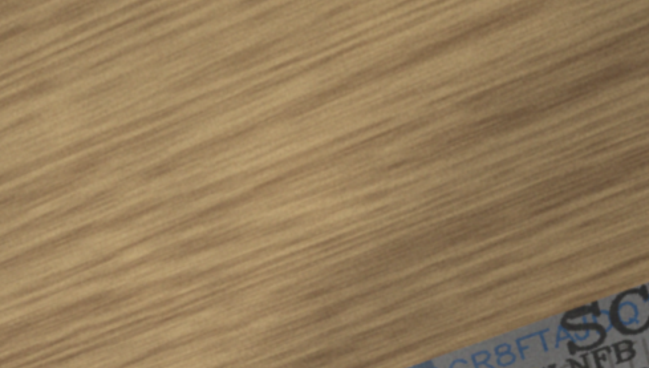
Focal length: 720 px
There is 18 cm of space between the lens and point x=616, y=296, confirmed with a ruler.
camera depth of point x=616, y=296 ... 18 cm
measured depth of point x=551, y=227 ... 17 cm
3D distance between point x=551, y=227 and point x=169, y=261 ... 9 cm
